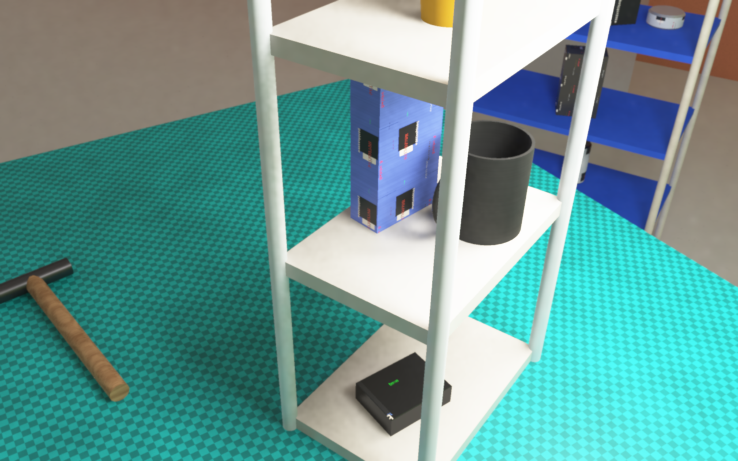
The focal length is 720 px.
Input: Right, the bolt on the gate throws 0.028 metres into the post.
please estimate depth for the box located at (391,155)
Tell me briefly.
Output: Estimated at 0.701 metres.
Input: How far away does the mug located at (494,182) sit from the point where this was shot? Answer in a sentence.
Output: It's roughly 0.684 metres from the lens.
